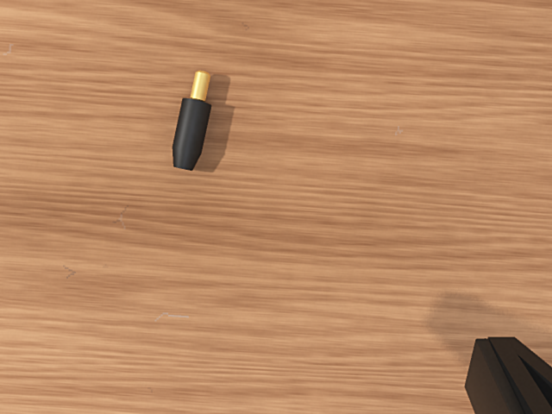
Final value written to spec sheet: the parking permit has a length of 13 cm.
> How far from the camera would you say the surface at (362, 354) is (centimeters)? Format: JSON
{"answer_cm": 19.8}
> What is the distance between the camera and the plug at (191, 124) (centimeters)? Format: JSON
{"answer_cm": 18.6}
